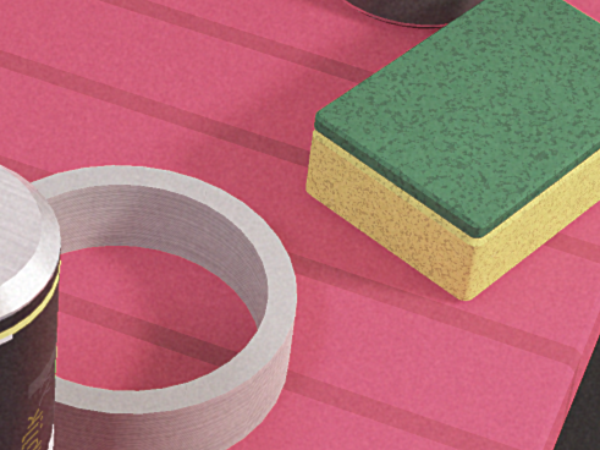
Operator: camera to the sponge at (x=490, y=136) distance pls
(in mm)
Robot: 721
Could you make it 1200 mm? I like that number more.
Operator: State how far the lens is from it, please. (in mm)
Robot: 721
